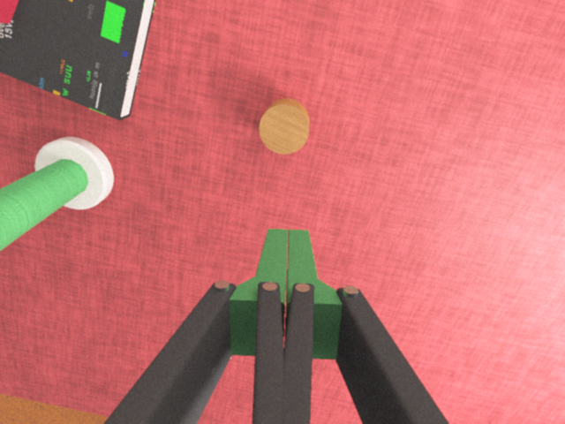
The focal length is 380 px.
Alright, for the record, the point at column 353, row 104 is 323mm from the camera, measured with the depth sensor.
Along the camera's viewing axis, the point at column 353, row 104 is 323mm out.
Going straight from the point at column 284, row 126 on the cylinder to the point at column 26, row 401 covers 1905mm.
